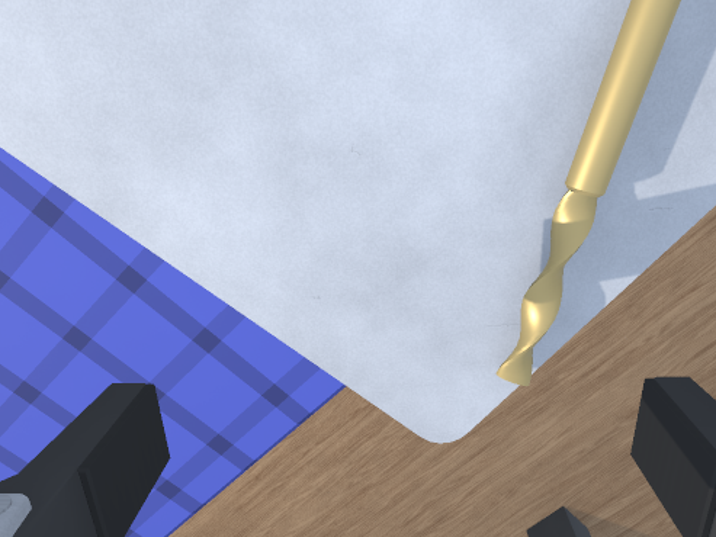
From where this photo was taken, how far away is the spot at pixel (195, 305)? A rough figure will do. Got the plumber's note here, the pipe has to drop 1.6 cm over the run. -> 17 cm.
